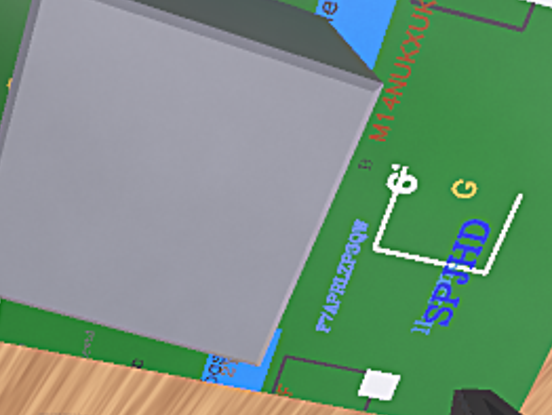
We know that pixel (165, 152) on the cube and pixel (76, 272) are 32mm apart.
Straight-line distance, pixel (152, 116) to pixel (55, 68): 20mm.
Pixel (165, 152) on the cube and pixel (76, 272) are 32mm apart.
